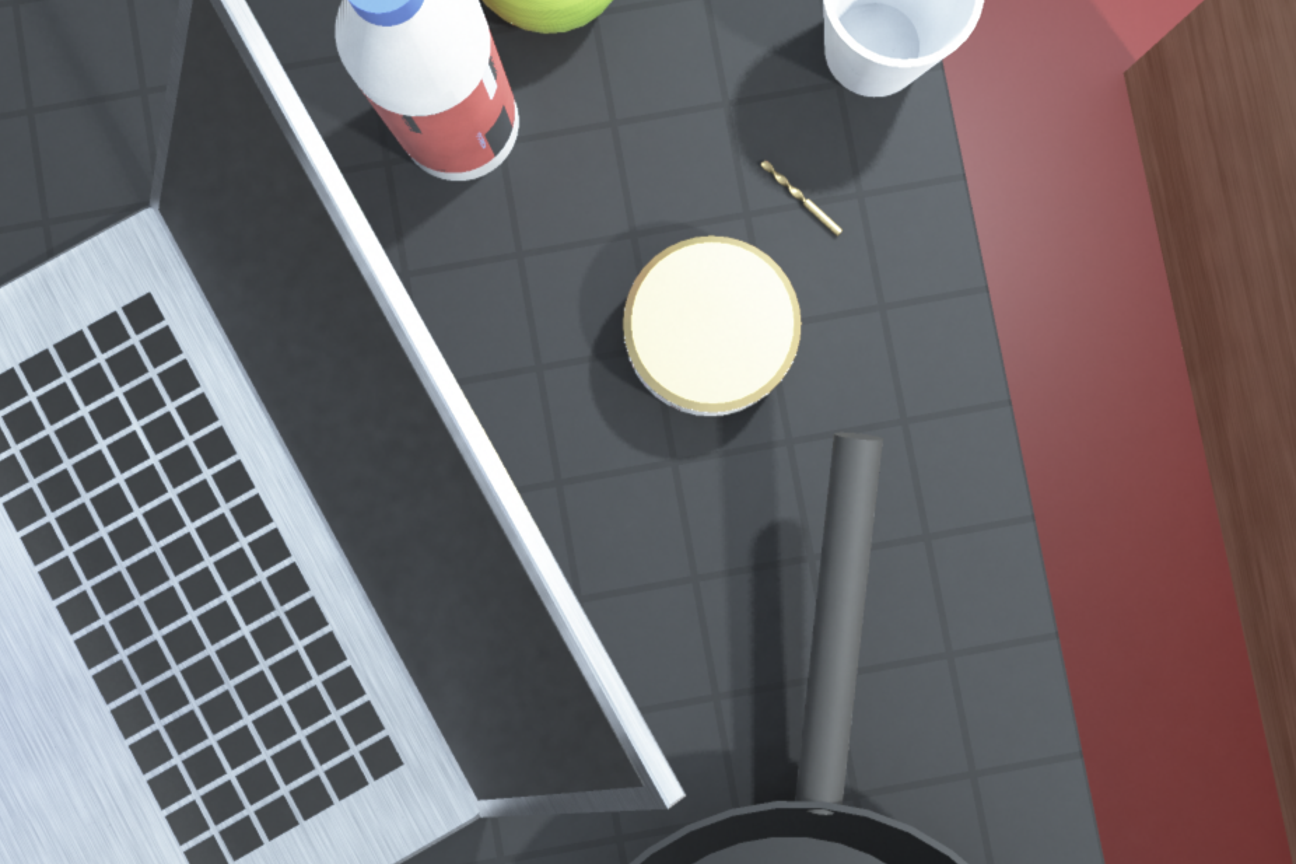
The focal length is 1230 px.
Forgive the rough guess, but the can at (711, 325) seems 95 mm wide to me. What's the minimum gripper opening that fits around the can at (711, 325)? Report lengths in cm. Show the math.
Depth ~ 58.6 cm
Edge pixels: (648, 388), (774, 262)
Span in the image = sqrt((774 - 648)**2 + (388 - 262)**2) = 178 px
Physical span = depth * span in the image / focal length = 58.6 * 178 / 1230 = 8.5 cm
